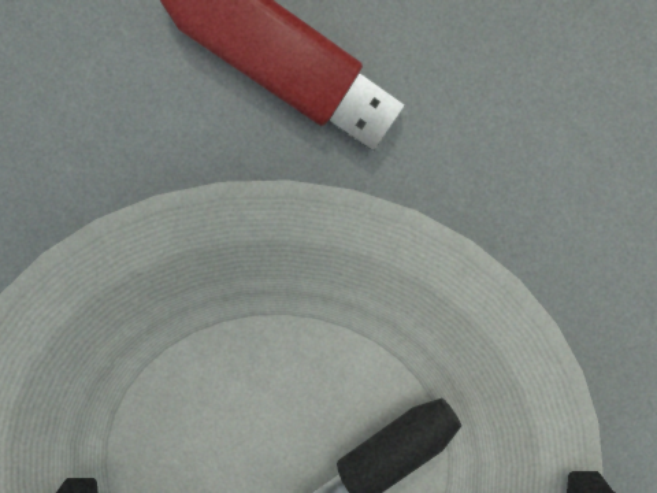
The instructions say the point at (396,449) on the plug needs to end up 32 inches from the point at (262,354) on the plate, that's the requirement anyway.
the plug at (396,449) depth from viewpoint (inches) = 5.1
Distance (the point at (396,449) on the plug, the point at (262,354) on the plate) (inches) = 1.5
